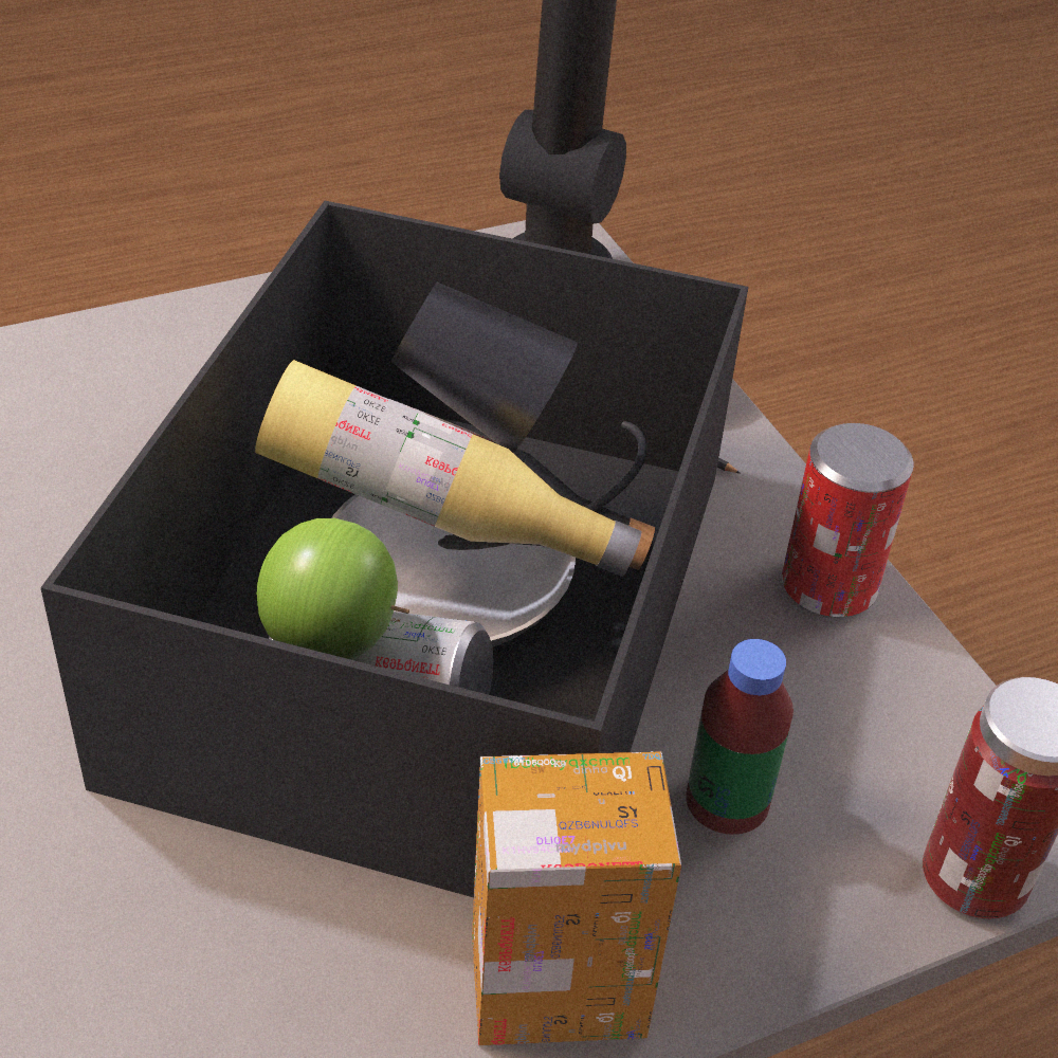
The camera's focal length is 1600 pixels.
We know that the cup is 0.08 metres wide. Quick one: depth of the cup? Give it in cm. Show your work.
True size ≈ 8.0 cm (your figure)
Edges: (413, 322), (548, 399)
Size in pixels = √((548 − 413)² + (399 − 322)²) = 155 px
Distance from the camera = focal length × true size / size in pixels = 1600 × 8.0 / 155 = 82.6 cm
